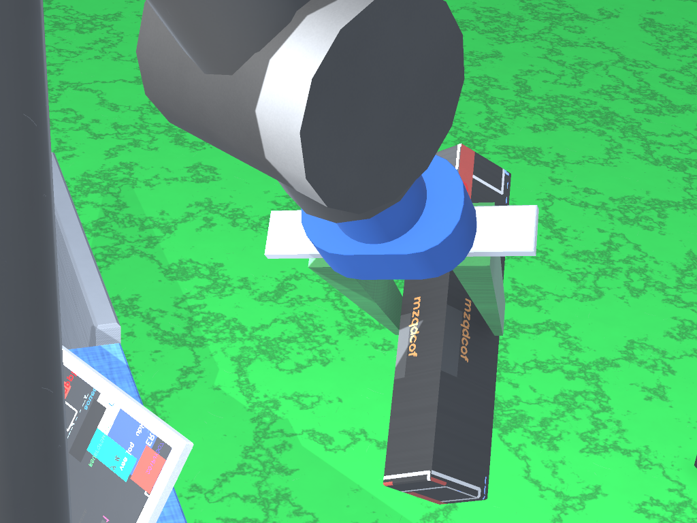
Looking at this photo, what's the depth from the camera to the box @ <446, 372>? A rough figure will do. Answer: 67 cm
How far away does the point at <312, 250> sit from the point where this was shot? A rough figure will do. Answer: 61 cm
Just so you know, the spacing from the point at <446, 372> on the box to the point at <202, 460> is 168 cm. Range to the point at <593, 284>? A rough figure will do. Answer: 301 cm
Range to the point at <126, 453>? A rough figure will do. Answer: 93 cm
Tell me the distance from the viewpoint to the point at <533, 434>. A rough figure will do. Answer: 248 cm
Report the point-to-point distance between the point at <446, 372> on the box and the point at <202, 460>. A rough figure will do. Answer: 168 cm
